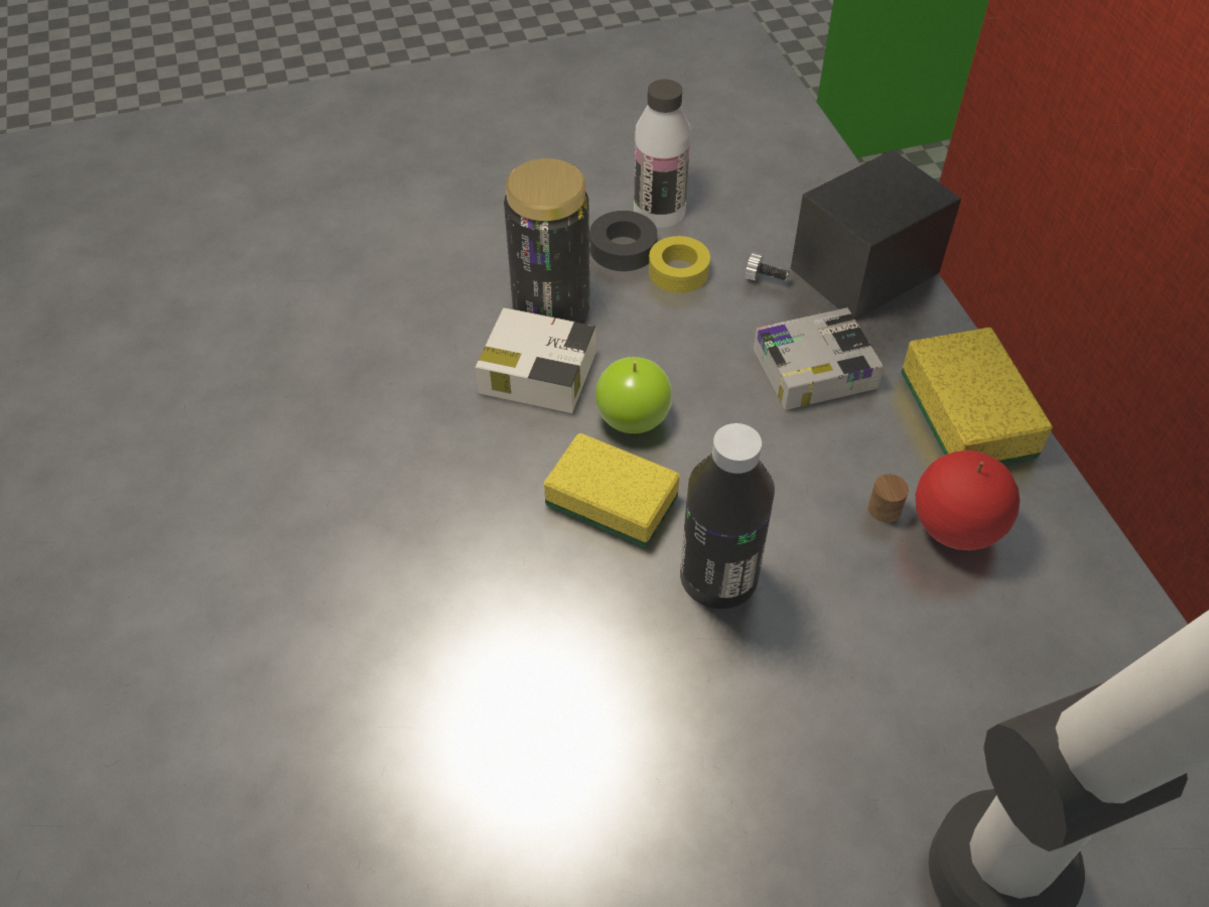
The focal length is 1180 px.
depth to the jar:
92.7 cm.
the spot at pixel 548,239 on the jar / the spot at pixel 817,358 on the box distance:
23.7 cm.
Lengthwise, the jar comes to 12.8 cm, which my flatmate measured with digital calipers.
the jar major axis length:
12.8 cm.
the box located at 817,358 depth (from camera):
95.5 cm.
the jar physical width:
6.5 cm.
